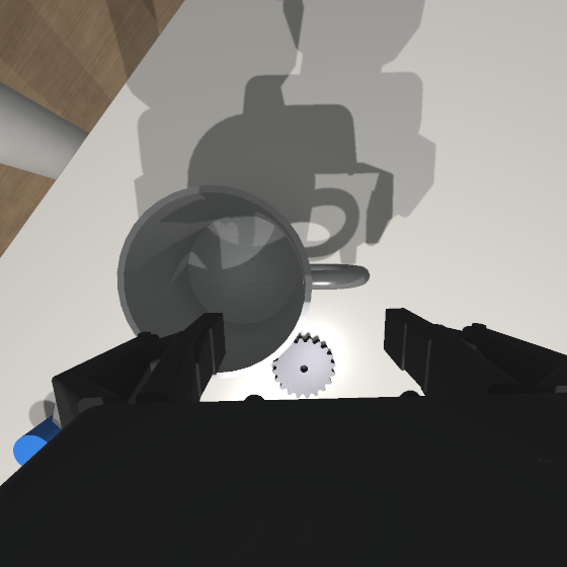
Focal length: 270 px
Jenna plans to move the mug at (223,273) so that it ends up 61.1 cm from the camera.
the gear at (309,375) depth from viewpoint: 21.3 cm
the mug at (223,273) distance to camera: 20.5 cm
